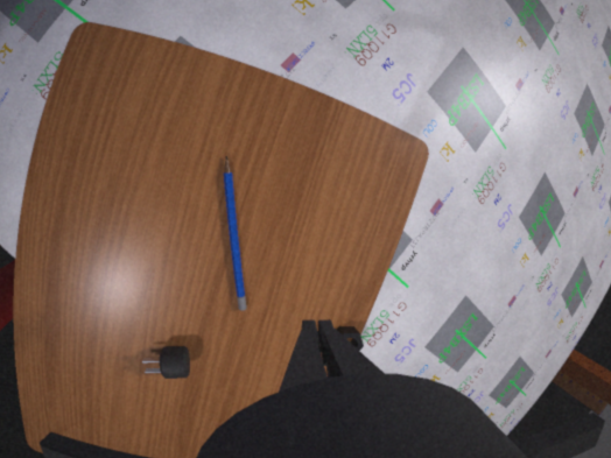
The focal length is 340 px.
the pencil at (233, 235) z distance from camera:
30 cm
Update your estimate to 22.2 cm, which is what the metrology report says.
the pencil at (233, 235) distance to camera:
22.2 cm
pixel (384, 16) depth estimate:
22.1 cm
